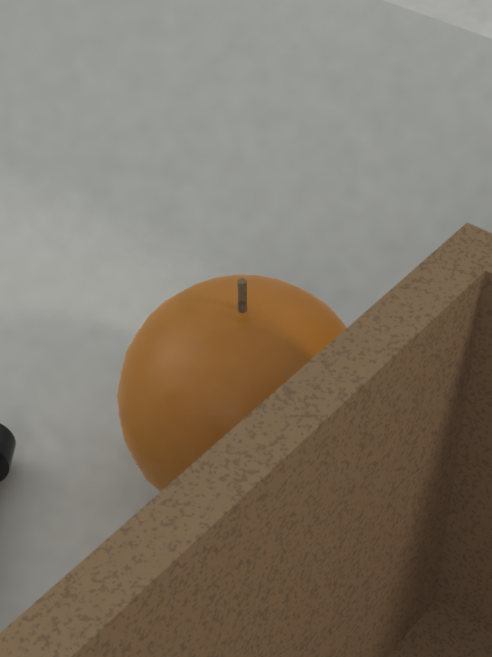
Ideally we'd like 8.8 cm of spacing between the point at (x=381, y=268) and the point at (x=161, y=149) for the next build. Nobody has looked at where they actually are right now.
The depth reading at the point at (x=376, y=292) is 46.3 cm.
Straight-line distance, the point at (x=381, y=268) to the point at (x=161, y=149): 11.5 cm.
